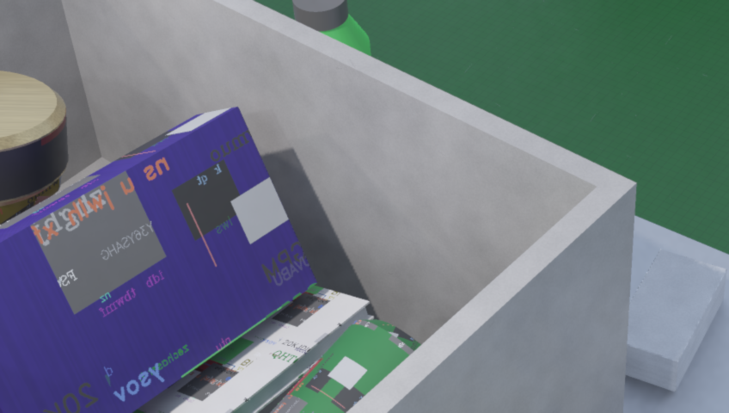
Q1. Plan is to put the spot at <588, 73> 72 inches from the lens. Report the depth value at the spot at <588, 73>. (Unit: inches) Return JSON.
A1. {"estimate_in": 84.1}

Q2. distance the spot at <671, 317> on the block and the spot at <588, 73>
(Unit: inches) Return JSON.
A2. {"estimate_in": 56.3}

